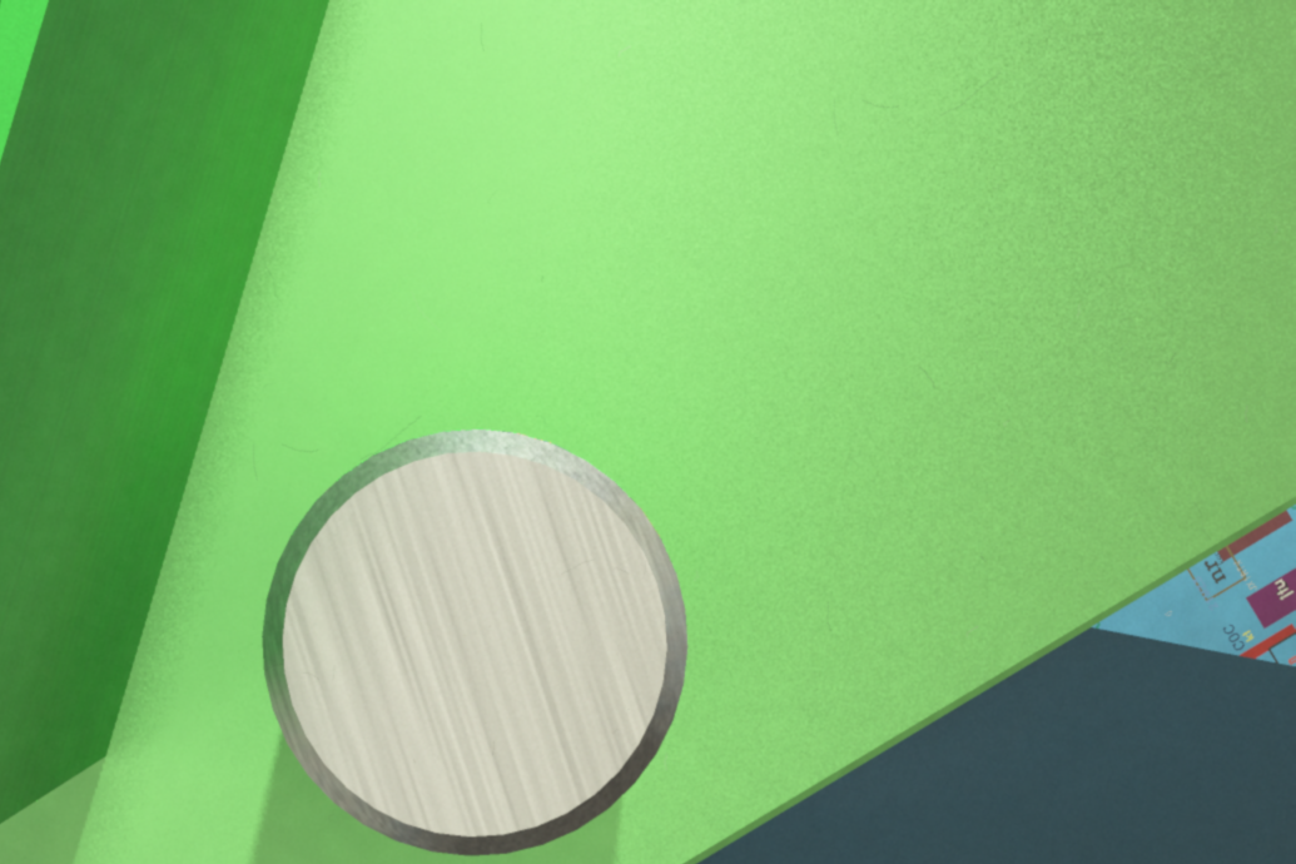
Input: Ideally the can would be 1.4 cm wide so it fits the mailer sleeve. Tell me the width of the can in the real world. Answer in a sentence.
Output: Edge to edge, the can spans 7.3 cm.
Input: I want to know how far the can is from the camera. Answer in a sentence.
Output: The can is at a depth of 35.1 cm.
